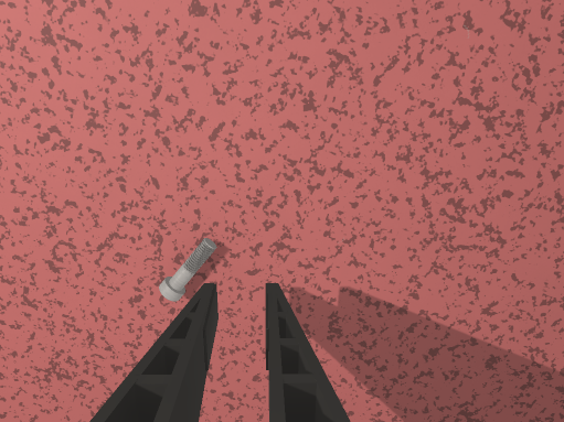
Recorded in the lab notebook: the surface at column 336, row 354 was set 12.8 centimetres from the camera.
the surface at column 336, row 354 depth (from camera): 12.8 centimetres
